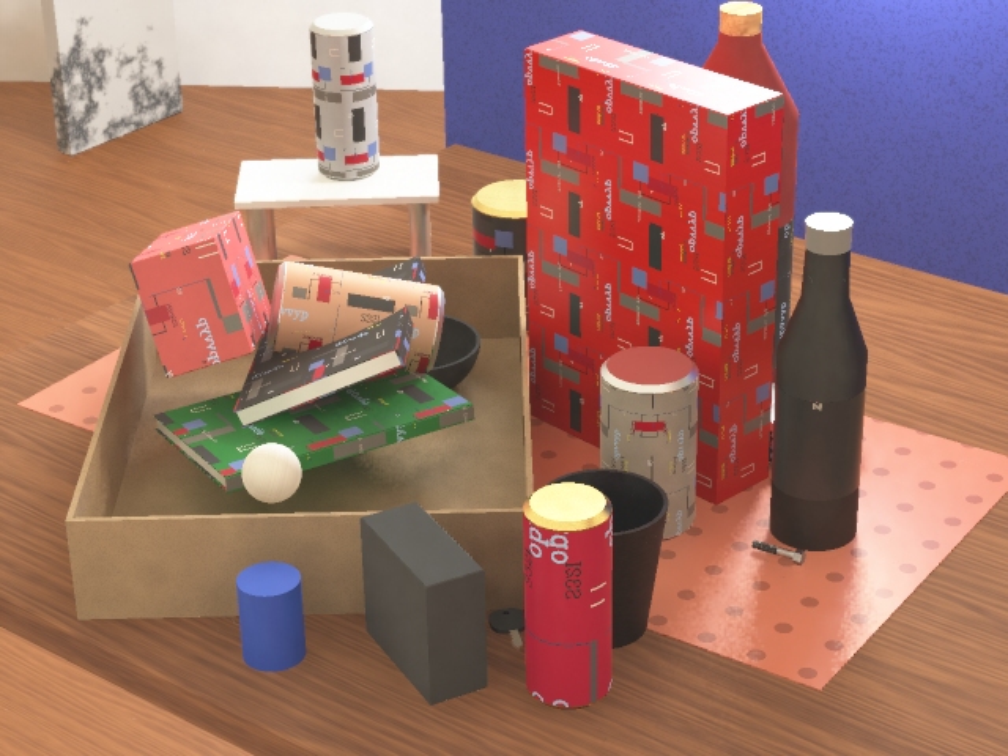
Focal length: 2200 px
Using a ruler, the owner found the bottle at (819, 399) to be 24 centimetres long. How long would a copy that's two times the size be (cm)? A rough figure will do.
48
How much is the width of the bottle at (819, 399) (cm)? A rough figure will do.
6
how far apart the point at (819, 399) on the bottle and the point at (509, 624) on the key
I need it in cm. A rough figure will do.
26
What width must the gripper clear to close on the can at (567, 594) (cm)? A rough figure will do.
5
